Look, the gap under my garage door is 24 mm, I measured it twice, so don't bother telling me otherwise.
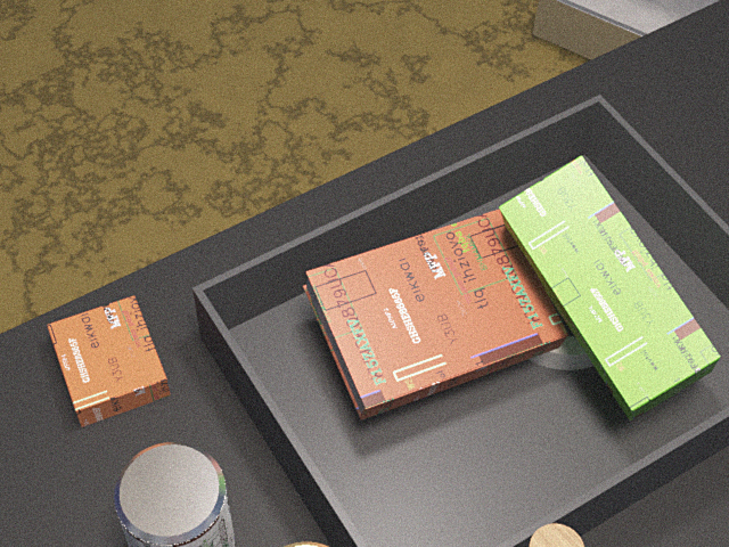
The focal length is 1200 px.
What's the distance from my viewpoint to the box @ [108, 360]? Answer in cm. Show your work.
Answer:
Actual size ≈ 7.2 cm
Endpoints: (64, 376), (152, 346)
Size in the image = √((152 − 64)² + (376 − 346)²) = 93 px
Distance = focal length × actual size ÷ size in the image = 1200 × 7.2 ÷ 93 = 92.9 cm
